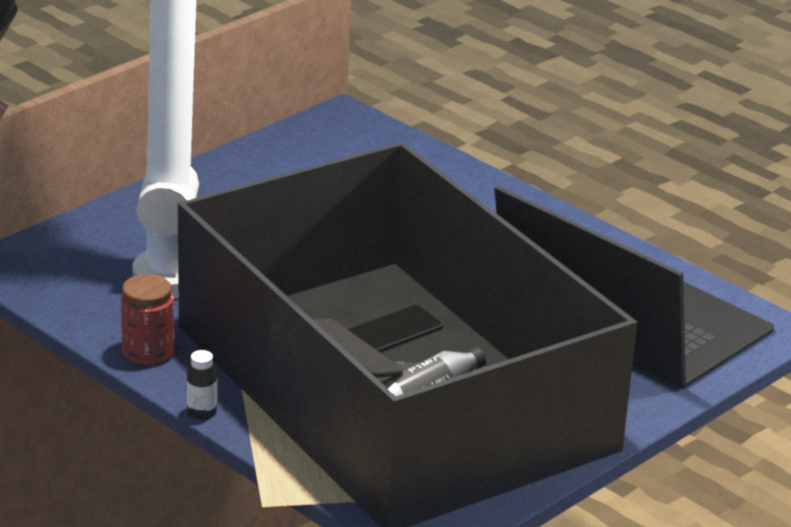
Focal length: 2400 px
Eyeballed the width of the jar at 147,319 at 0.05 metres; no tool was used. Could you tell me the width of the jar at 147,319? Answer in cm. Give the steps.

Distance from the camera ≈ 357.7 cm
Edge pixels: (121, 320), (173, 320)
Size in the image = 173 - 121 = 52 px
True size = distance from the camera · size in the image / focal length = 357.7 · 52 / 2400 = 7.8 cm
